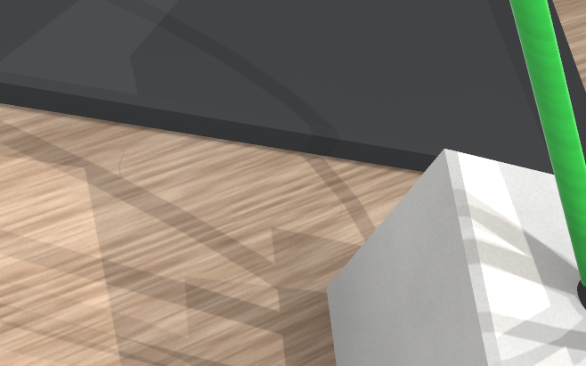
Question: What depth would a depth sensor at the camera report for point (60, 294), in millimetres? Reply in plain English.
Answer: Its depth is about 355 millimetres.

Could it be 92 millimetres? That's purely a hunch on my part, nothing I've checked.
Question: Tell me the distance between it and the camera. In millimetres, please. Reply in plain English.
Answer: Looks like 355 millimetres.

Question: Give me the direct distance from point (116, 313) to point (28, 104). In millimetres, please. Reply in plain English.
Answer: Around 63 millimetres, point to point.

